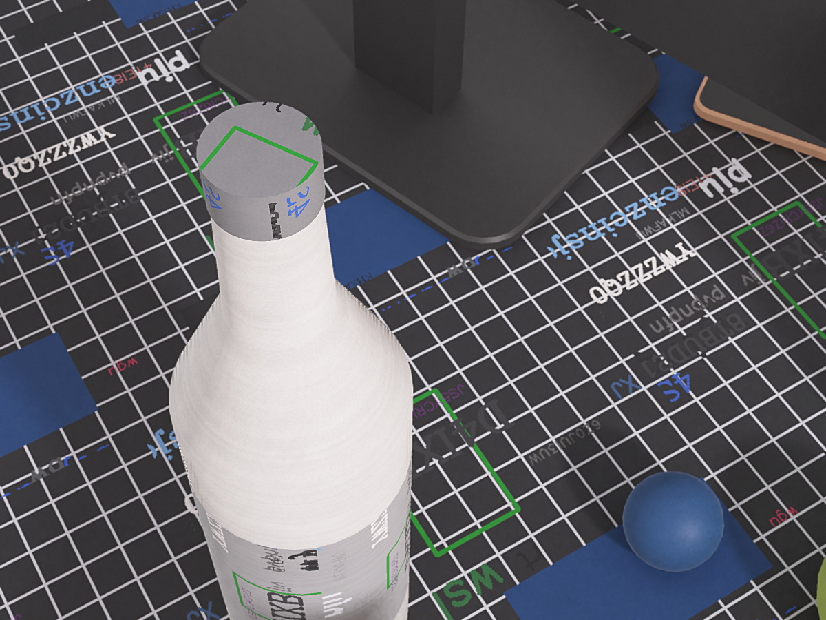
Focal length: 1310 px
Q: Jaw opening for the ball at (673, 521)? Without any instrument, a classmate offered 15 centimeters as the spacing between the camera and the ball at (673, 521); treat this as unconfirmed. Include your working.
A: Distance from the camera ~ 55.5 cm
Edge pixels: (623, 521), (723, 521)
Size in pixels = 723 - 623 = 100 px
Physical size = distance from the camera * size in pixels / focal length = 55.5 * 100 / 1310 = 4.2 cm
